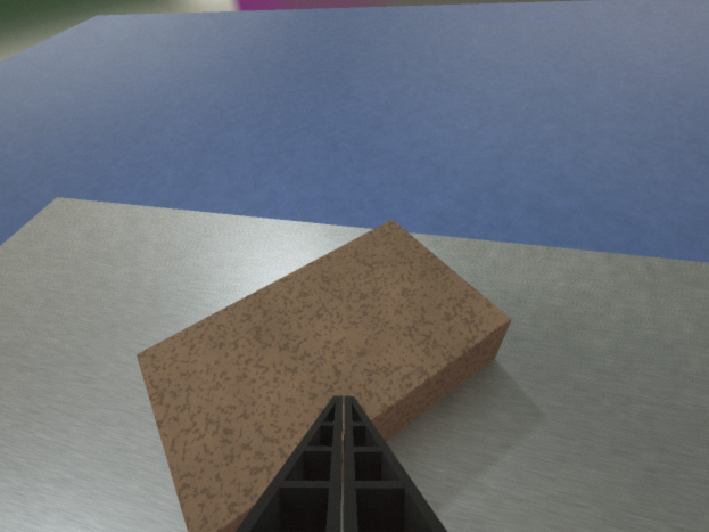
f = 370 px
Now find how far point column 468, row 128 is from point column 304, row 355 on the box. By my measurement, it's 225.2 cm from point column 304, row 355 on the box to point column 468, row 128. 225.2 cm.
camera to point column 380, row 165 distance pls 202.3 cm.
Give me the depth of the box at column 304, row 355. 25.8 cm.
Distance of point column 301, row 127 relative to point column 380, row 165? 69.3 cm.
